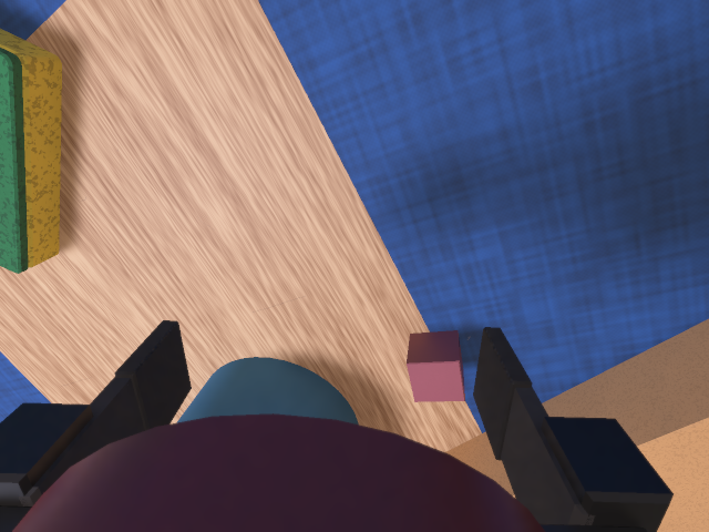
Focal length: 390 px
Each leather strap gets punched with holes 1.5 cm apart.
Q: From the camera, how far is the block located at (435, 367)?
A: ~19 cm
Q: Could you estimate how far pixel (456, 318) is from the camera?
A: ~20 cm
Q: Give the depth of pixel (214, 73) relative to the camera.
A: ~17 cm
